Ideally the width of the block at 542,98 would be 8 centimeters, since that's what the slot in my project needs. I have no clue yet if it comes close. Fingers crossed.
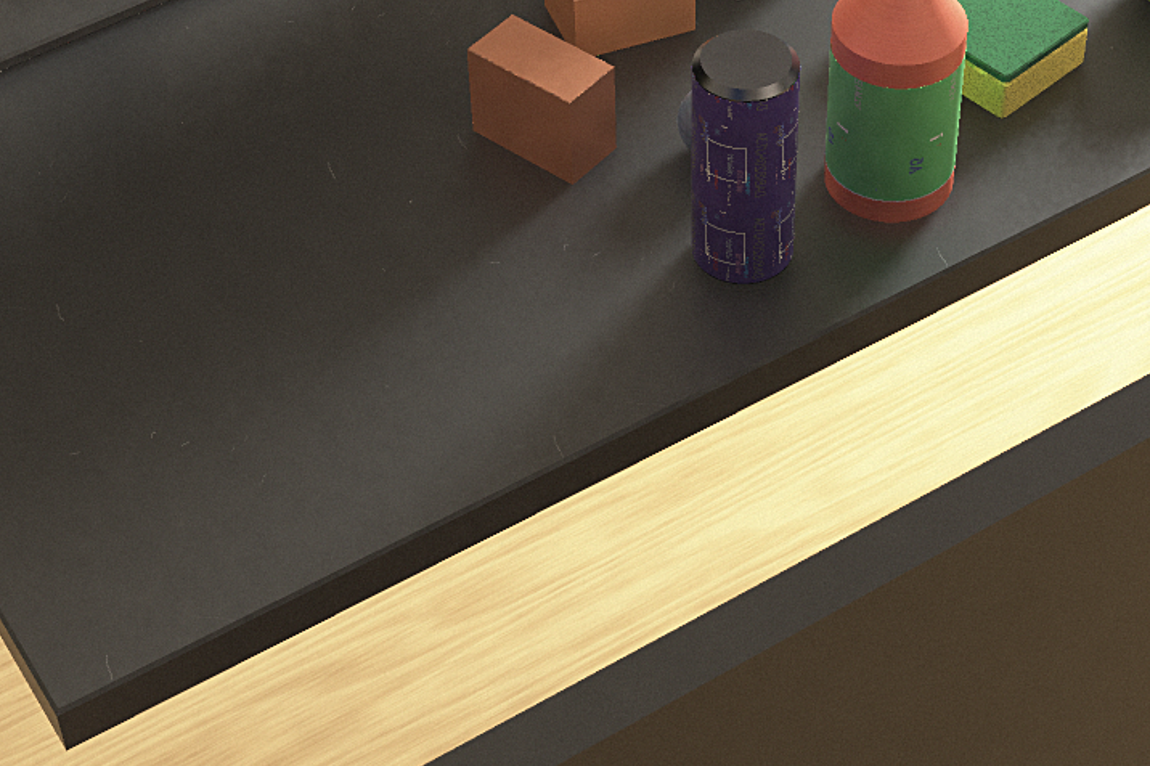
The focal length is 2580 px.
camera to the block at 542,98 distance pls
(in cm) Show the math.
Physical size ≈ 9.0 cm
Edge pixels: (468, 58), (615, 138)
Size in pixels = sqrt((615 - 468)^2 + (138 - 58)^2) = 167 px
Distance from the camera = focal length * physical size / size in pixels = 2580 * 9.0 / 167 = 139.0 cm
